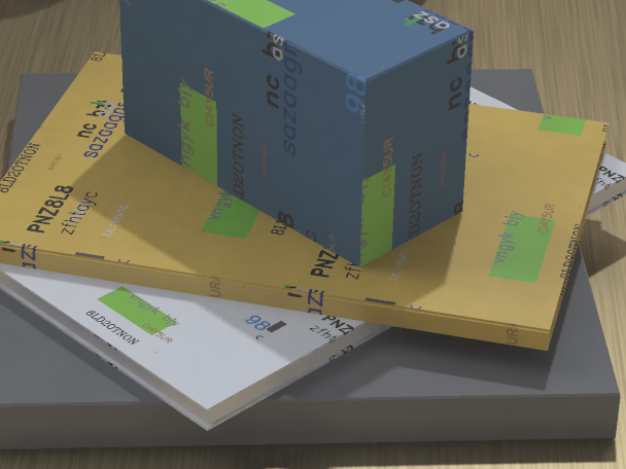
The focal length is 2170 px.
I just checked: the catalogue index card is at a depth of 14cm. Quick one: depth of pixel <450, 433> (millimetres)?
820
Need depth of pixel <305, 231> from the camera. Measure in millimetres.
864
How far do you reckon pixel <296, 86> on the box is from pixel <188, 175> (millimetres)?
90
